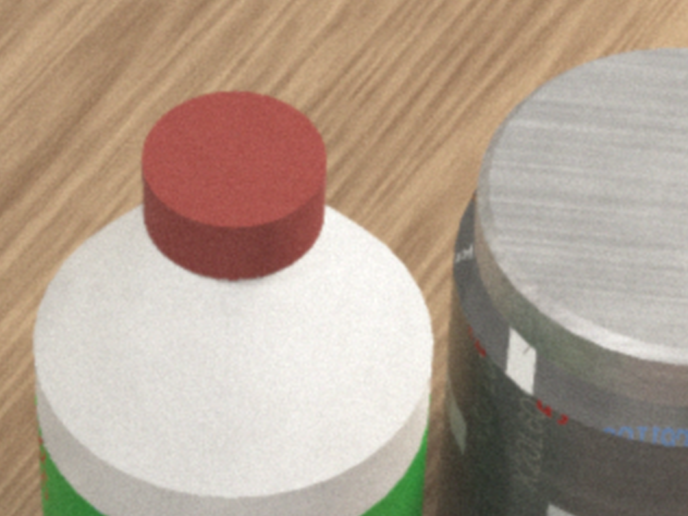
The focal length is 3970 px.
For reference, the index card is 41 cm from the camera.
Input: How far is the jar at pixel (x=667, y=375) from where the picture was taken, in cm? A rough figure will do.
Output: approx. 68 cm
